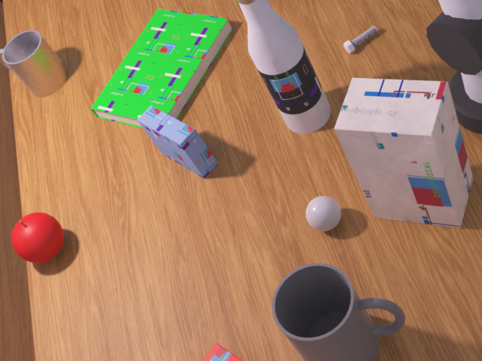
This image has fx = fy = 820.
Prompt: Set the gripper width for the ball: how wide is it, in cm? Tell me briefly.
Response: The width of the ball is 3.8 centimetres.

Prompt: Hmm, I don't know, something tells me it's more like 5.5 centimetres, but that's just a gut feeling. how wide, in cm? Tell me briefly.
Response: Edge to edge, the ball spans 3.8 centimetres.

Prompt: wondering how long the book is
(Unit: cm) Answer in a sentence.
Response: The span of the book along its longest direction is 19.7 centimetres.

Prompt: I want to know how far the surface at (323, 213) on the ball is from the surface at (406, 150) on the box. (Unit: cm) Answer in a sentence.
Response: Measured point to point, the surface at (323, 213) on the ball and the surface at (406, 150) on the box are 15.5 centimetres apart.

